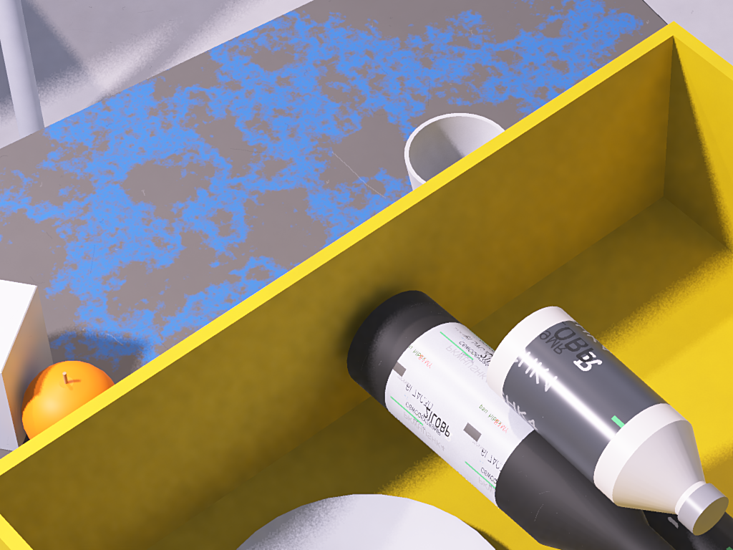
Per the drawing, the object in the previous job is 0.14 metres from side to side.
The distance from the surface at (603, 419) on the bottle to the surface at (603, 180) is 0.3 metres.
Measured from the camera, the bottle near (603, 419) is 1.7 metres away.
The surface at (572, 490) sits 1.7 metres from the camera.
